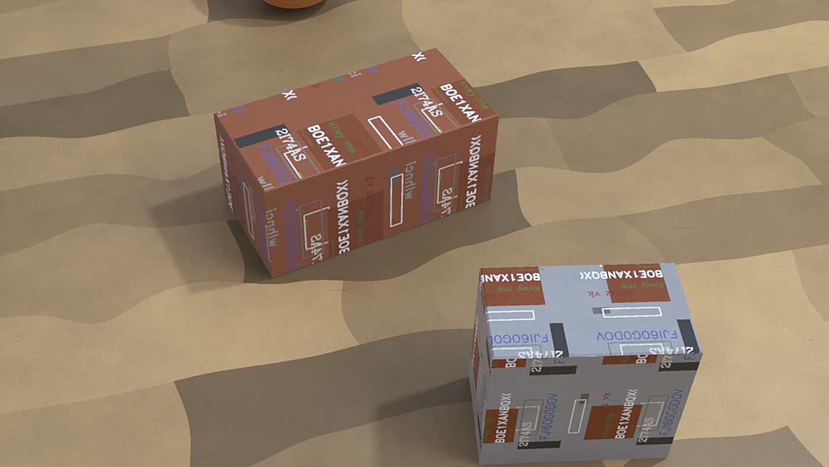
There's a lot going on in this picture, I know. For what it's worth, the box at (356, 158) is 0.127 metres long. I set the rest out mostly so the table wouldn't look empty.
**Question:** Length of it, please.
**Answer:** 0.127 metres

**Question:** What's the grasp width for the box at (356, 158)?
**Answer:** 0.074 metres

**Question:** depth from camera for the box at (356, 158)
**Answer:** 0.435 metres

